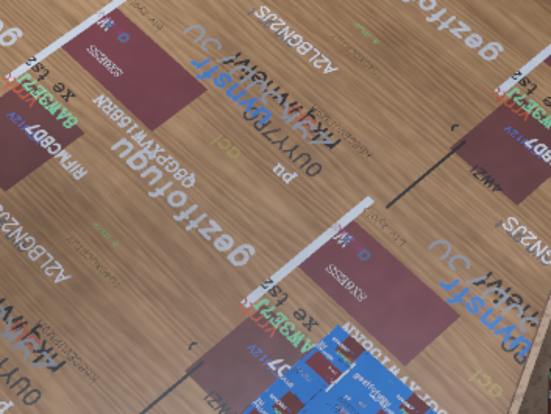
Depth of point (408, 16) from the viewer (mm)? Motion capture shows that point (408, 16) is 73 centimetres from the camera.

730 millimeters

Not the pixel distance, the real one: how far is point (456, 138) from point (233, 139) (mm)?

110 millimeters

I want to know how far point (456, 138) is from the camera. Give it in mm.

692 millimeters

